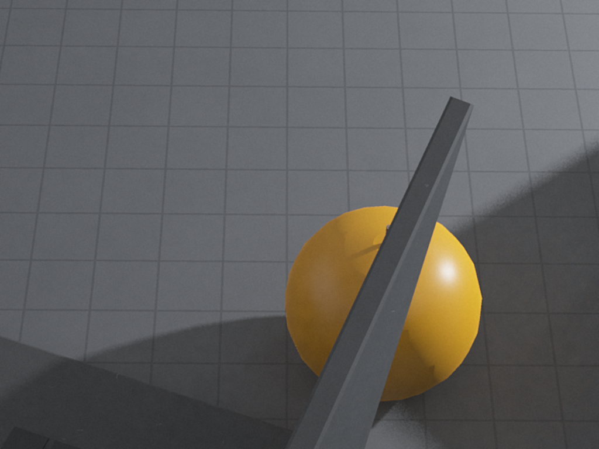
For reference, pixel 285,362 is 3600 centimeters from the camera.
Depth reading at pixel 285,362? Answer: That 3600 centimeters doesn't fit this picture. I'd estimate 72.8 centimeters.
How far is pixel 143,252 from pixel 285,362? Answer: 9.3 centimeters.
